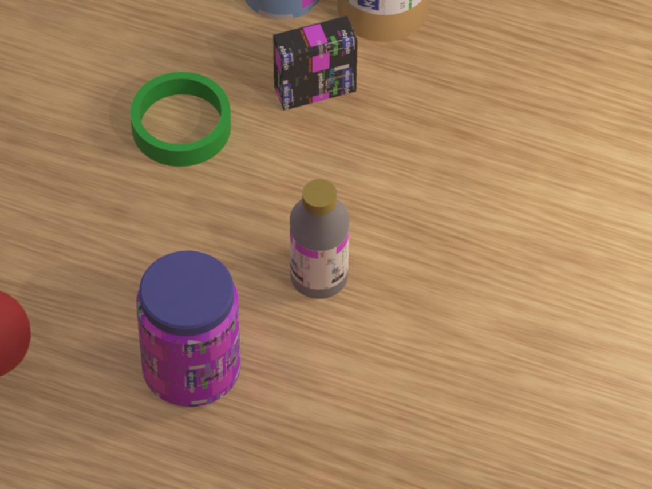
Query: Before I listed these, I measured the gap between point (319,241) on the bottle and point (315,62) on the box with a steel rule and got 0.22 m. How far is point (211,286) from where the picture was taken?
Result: 2.4 m.
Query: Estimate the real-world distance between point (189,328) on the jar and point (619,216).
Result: 0.45 m.
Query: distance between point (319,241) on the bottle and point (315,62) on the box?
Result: 0.22 m.
